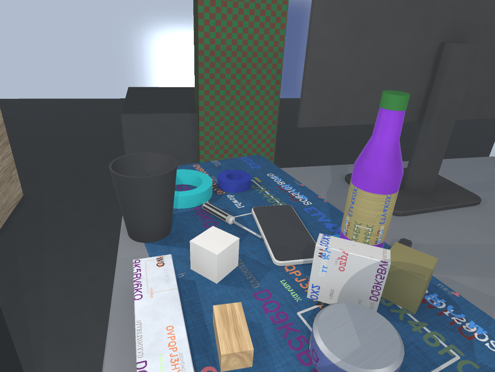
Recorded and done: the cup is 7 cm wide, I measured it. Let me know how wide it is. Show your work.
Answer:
Real size = 7.0 cm (your figure)
Answer: 7.0 cm
